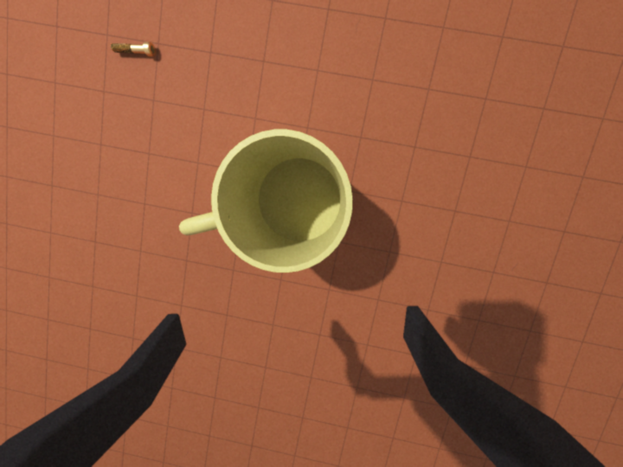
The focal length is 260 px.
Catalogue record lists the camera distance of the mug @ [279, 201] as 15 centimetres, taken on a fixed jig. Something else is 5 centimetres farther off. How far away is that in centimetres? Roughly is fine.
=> It works out to 20 centimetres.
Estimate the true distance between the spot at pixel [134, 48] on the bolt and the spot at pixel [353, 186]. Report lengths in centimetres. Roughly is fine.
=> I get 14 centimetres.
